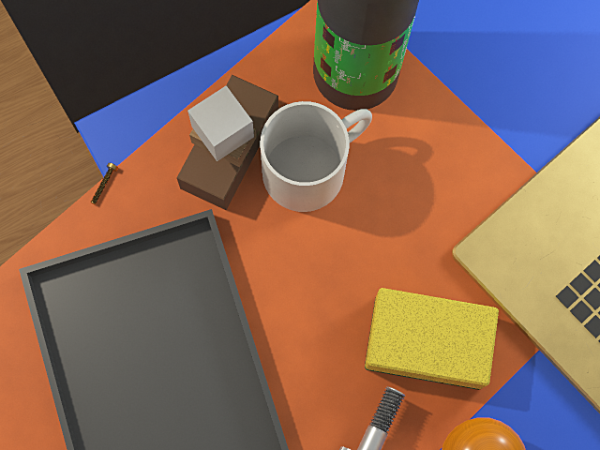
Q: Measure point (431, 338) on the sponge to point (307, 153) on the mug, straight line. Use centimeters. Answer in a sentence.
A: From point (431, 338) on the sponge to point (307, 153) on the mug it is 22.4 centimetres.
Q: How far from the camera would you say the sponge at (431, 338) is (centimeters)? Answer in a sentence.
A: The distance between the lens and the sponge at (431, 338) is 93.8 centimetres.
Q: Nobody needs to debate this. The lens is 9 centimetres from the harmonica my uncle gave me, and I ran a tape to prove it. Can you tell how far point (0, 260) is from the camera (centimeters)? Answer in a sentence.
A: Seen from the camera, point (0, 260) lies at a depth of 163.8 centimetres.
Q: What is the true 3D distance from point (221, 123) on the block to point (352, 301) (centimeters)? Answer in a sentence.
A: As the crow flies, point (221, 123) on the block to point (352, 301) is 21.5 centimetres.
